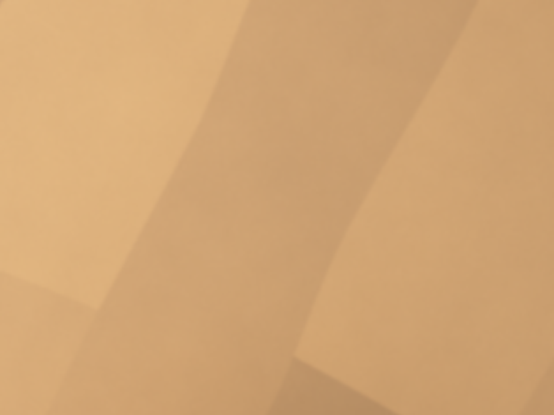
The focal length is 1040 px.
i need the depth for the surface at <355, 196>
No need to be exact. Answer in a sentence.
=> Along the camera's viewing axis, the surface at <355, 196> is 28cm out.
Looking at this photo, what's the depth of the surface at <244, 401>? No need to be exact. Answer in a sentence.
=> The depth of the surface at <244, 401> is 28cm.
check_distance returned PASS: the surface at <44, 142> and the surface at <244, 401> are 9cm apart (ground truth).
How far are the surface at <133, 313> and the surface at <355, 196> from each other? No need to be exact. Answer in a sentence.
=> The 3D distance between the surface at <133, 313> and the surface at <355, 196> comes to 7cm.
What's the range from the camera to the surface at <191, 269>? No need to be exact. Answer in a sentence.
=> The surface at <191, 269> is at a depth of 28cm.
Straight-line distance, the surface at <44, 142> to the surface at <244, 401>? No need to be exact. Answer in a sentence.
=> Going straight from the surface at <44, 142> to the surface at <244, 401> covers 9cm.
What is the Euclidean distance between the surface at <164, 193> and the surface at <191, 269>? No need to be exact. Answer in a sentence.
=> Measured point to point, the surface at <164, 193> and the surface at <191, 269> are 2cm apart.
